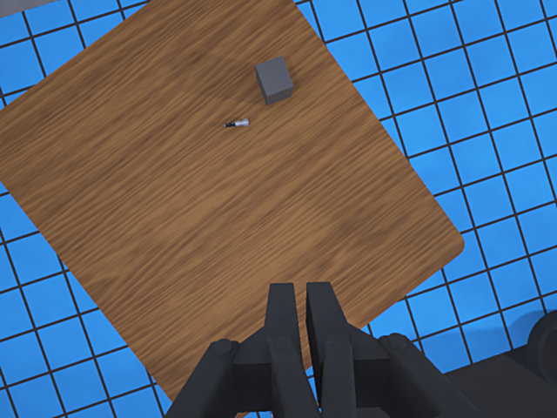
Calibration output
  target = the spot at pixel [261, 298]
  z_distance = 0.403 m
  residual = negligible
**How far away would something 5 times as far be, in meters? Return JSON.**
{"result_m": 2.015}

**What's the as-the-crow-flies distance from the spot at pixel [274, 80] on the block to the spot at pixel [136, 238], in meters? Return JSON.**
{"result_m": 0.209}

